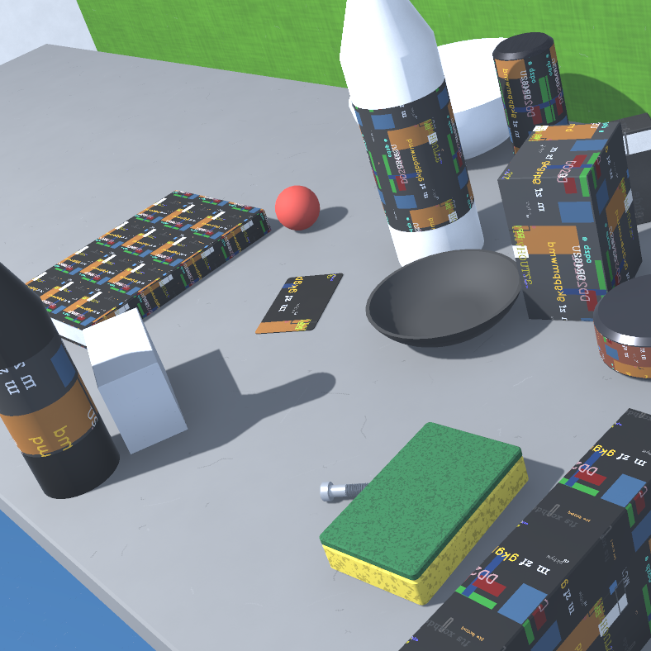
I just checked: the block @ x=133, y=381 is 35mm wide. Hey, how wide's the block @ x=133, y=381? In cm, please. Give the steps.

Actual span = 3.5 cm (from the question)
There's nothing to calculate: the width is 3.5 cm.
